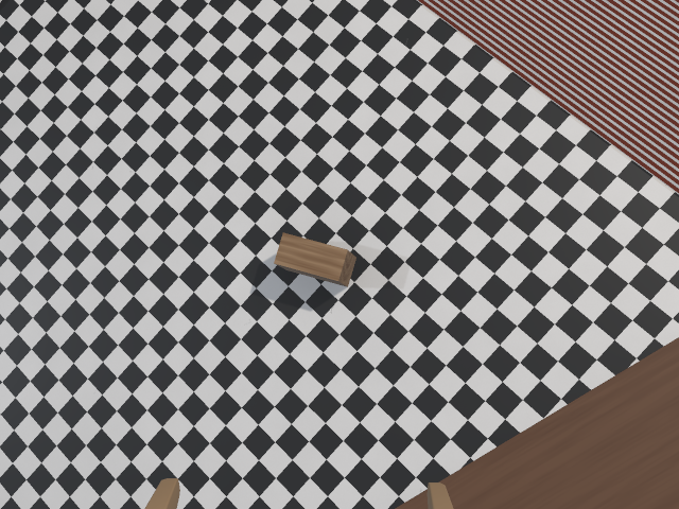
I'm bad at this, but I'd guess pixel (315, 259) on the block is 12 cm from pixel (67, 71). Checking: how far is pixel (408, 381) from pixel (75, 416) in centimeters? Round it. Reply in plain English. Straight-line distance, pixel (408, 381) to pixel (75, 416): 21 cm.
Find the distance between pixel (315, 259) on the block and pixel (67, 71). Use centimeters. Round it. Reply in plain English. As the crow flies, pixel (315, 259) on the block to pixel (67, 71) is 24 cm.
